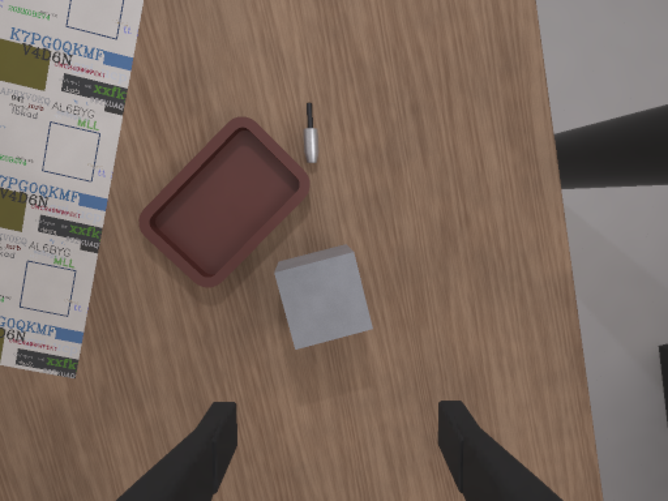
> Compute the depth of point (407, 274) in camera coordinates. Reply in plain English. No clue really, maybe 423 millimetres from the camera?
About 336 millimetres.
